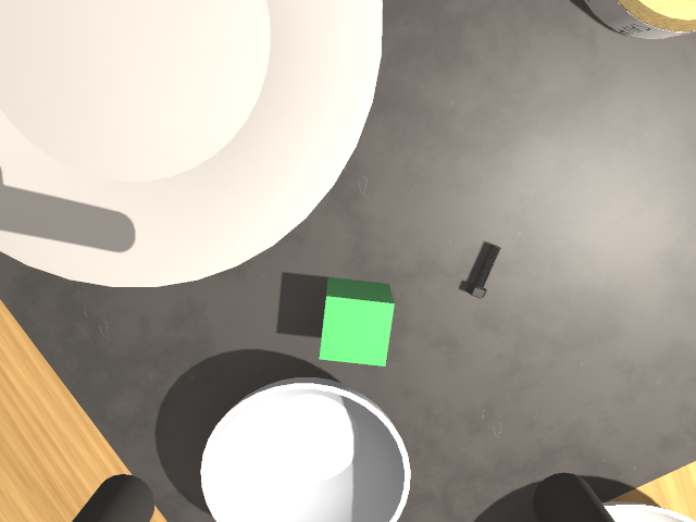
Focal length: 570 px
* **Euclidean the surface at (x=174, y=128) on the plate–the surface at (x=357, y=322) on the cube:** 131 millimetres
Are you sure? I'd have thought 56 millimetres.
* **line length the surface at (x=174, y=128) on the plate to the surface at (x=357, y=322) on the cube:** 131 millimetres
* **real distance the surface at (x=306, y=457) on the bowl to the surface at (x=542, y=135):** 218 millimetres
